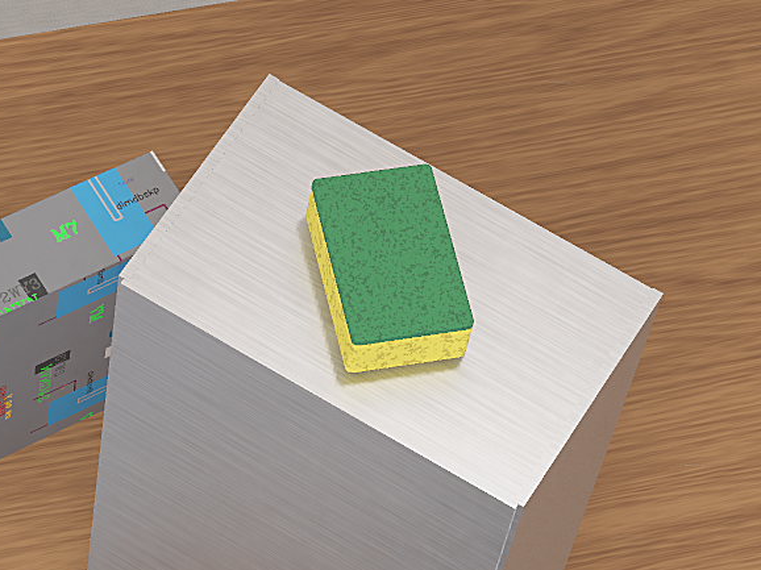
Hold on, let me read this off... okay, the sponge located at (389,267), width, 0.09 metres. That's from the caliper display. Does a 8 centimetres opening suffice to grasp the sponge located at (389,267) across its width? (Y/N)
N
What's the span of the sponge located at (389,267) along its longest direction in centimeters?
about 14 centimetres
